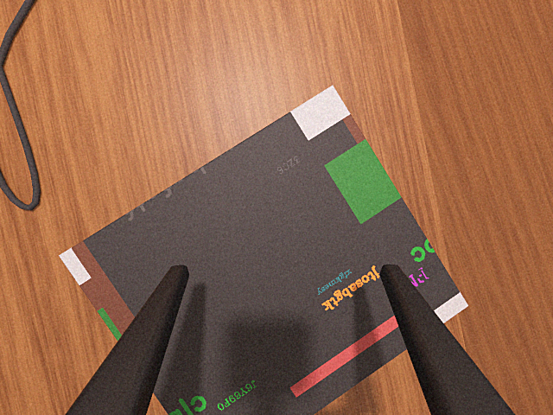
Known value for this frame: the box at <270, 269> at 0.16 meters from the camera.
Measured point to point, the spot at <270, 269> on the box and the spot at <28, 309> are 0.17 meters apart.
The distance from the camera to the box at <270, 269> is 0.16 meters.
